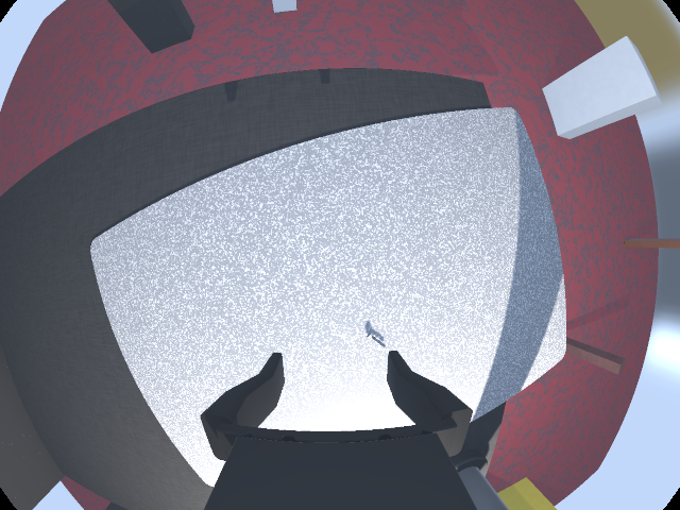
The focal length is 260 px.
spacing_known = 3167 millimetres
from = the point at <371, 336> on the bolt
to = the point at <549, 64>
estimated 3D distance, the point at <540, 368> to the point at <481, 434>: 153 millimetres
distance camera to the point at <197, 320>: 273 millimetres
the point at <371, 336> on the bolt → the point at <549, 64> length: 3167 millimetres
